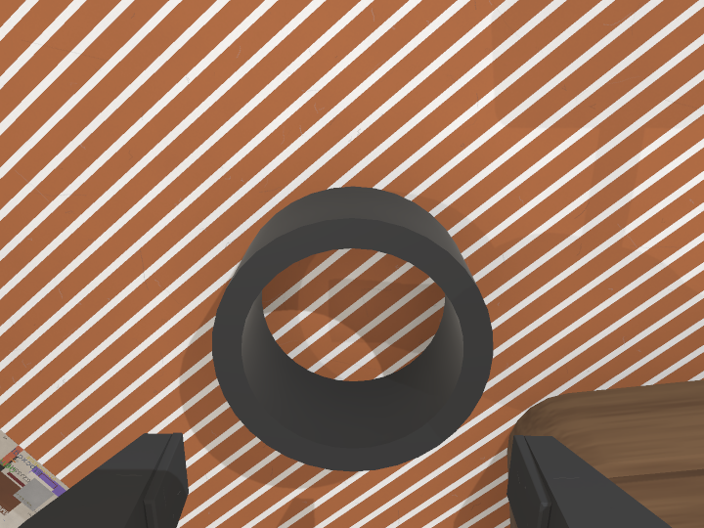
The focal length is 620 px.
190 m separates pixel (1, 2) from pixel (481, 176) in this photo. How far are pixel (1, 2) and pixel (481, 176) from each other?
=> That 190 m doesn't fit this picture. I'd estimate 186 mm.
